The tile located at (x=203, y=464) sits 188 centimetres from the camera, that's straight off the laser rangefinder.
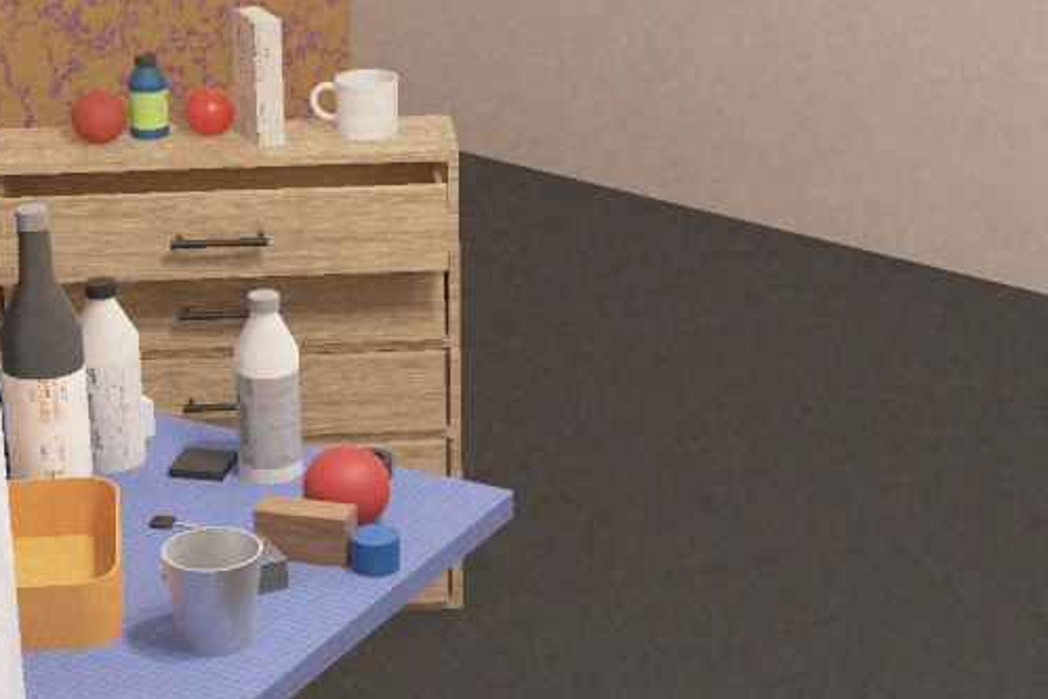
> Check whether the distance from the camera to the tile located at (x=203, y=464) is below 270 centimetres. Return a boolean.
true
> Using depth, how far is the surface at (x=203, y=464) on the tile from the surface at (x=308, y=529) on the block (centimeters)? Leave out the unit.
18
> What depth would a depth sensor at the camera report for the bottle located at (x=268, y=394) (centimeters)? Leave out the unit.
183
